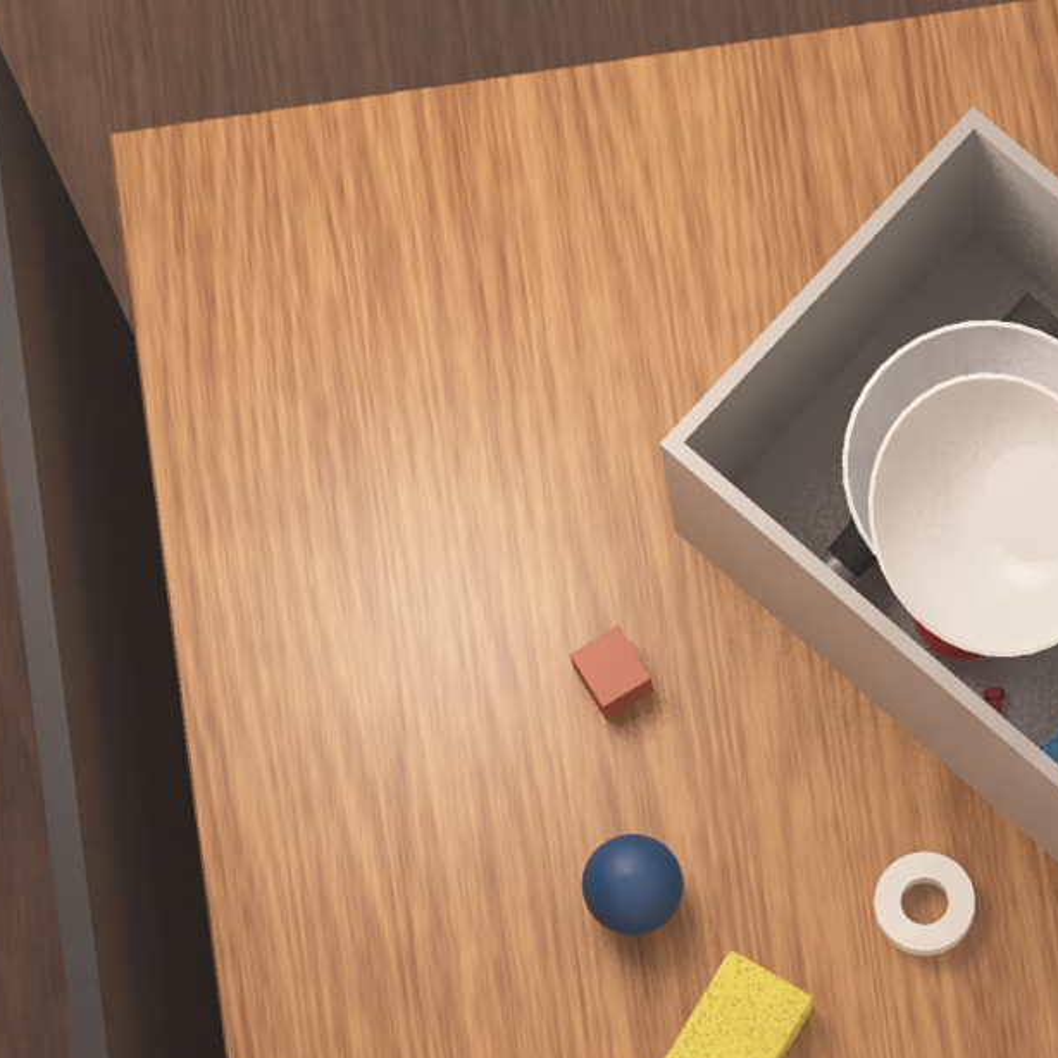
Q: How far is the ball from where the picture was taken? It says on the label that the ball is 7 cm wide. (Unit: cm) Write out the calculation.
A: Actual size = 7.0 cm (from the question)
Opposite edges: (581, 884), (683, 884)
Size in pixels = 683 - 581 = 102 px
Focal length ≈ 5840 px
Depth = focal length × actual size / size in pixels = 5840 × 7.0 / 102 = 400.8 cm
